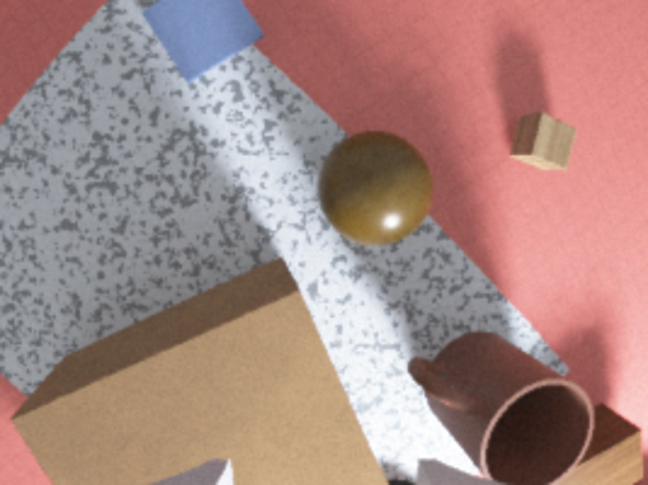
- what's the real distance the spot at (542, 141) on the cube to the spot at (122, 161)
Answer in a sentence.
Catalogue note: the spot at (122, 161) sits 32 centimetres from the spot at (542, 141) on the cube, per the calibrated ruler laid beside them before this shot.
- Measured in 3D, the distance from the spot at (542, 141) on the cube to the spot at (122, 161) is 32 centimetres.
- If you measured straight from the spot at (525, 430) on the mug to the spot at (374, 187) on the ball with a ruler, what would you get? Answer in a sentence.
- Measured in 3D, the distance from the spot at (525, 430) on the mug to the spot at (374, 187) on the ball is 24.8 centimetres.
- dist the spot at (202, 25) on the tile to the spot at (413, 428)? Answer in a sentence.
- Between the spot at (202, 25) on the tile and the spot at (413, 428), the distance is 37 centimetres.
